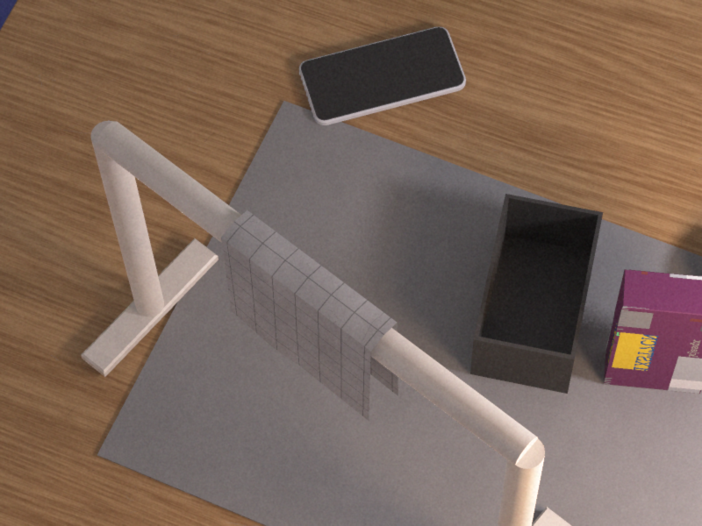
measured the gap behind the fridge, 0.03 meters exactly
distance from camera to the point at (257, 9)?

about 2.09 meters

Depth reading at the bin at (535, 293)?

about 1.94 meters

